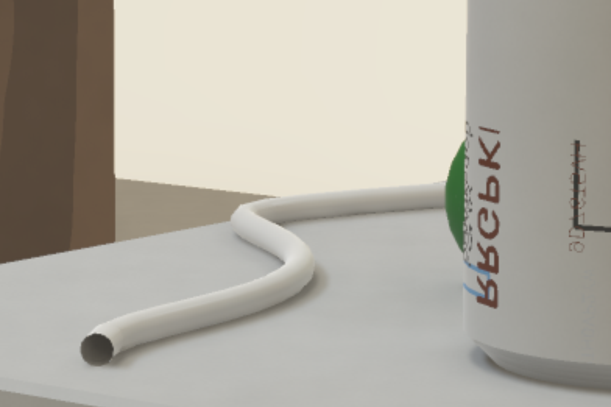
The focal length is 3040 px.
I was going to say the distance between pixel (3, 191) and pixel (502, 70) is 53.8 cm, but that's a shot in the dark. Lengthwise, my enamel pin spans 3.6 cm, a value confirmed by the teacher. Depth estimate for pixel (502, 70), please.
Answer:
I'd estimate 58 cm.
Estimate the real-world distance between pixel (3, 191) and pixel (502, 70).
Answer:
roughly 65.5 cm
